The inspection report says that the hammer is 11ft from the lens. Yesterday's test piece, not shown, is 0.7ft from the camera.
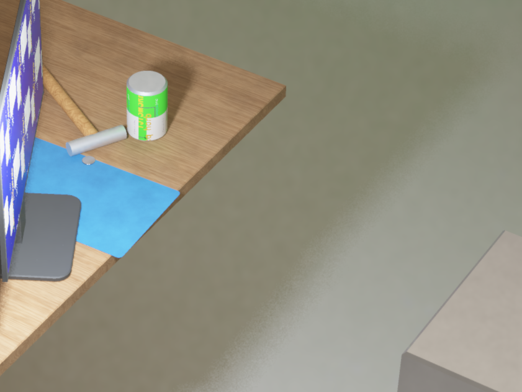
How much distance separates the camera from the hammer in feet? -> 11ft, as you mentioned.
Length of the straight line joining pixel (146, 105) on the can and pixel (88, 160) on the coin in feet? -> I get 0.4ft.
